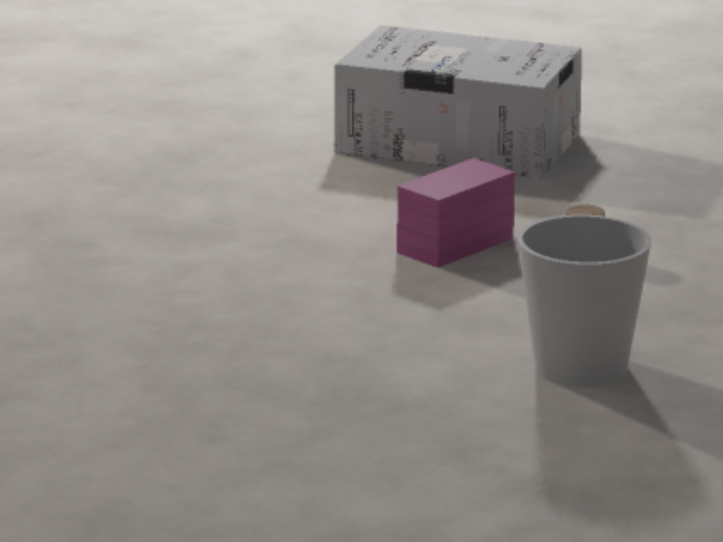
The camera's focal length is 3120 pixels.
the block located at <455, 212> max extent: 0.3 feet
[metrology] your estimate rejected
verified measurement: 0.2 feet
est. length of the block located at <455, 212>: 0.2 feet
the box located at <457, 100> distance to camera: 5.3 feet
